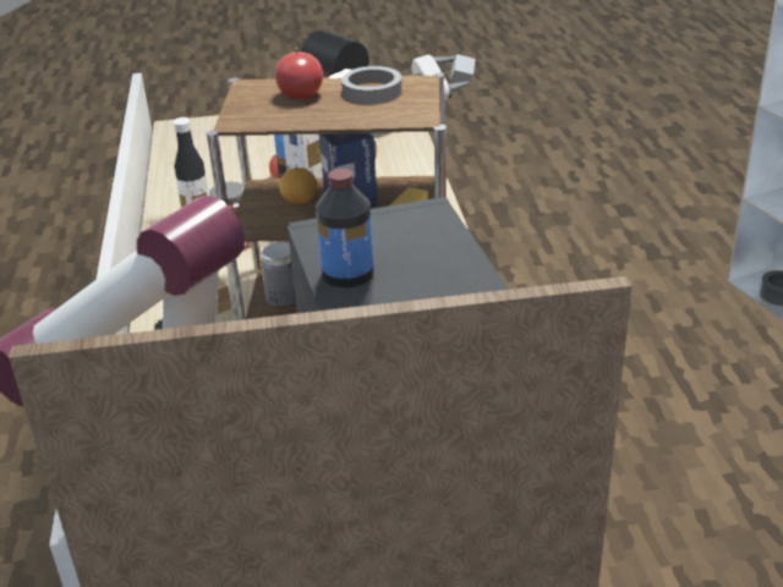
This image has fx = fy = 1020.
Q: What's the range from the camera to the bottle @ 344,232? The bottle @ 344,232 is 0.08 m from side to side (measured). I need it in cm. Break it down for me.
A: Real span ~ 8.0 cm, as given
Edge pixels: (318, 229), (371, 226)
Apparent span = sqrt((371 - 318)**2 + (229 - 226)**2) = 53 px
Depth = focal length * real span / apparent span = 1020 * 8.0 / 53 = 154.0 cm
